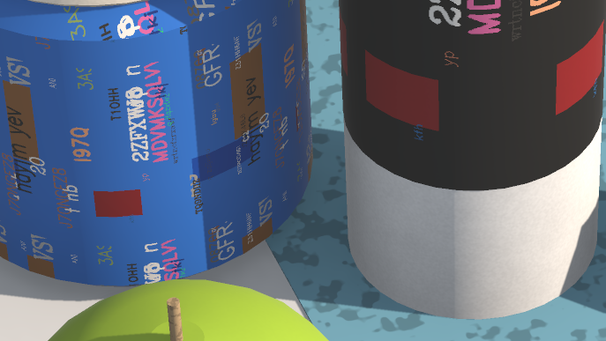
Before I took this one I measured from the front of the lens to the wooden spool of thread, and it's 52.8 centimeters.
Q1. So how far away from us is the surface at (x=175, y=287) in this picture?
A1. about 58.6 centimeters

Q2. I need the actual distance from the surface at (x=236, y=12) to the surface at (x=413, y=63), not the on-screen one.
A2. about 4.2 centimeters

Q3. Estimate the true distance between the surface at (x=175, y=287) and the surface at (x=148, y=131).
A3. about 6.9 centimeters

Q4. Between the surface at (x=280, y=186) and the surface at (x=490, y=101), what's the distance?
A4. about 7.4 centimeters

